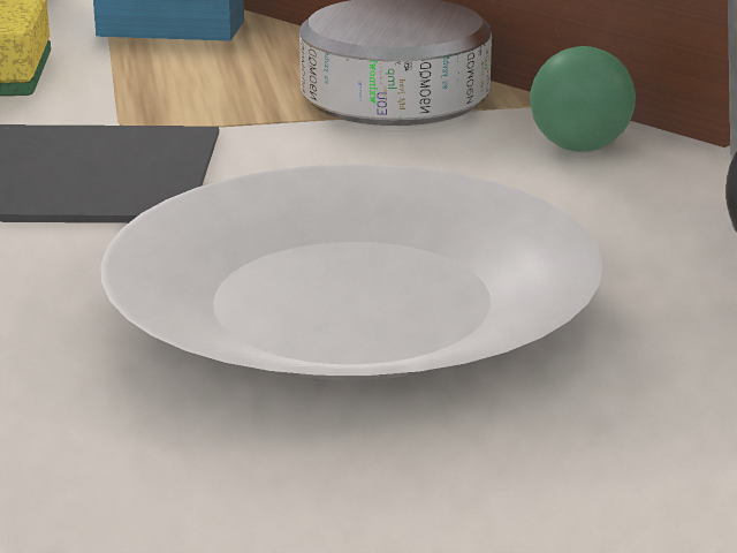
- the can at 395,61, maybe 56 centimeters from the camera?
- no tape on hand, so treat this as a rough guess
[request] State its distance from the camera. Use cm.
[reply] 69 cm
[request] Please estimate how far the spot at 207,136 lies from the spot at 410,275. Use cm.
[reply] 16.1 cm
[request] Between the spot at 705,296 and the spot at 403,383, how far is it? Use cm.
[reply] 11.9 cm
